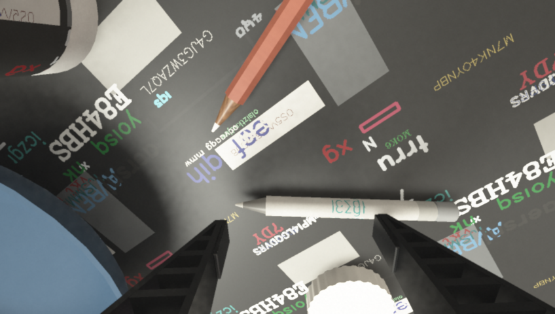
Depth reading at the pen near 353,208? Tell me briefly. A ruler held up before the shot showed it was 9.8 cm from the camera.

According to the information above, 9.8 cm.

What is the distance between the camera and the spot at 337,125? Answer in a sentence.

That's 9.3 cm.

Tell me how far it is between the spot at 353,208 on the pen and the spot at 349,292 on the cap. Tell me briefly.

Straight line: 4.3 cm.

